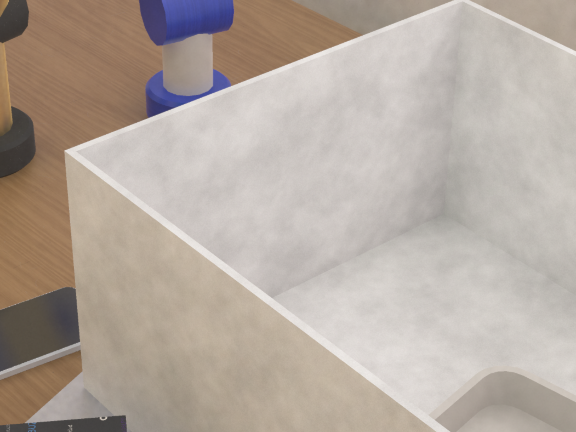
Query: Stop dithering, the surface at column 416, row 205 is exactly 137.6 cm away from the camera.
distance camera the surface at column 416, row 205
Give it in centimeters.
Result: 137.6
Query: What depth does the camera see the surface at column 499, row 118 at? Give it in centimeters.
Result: 130.3
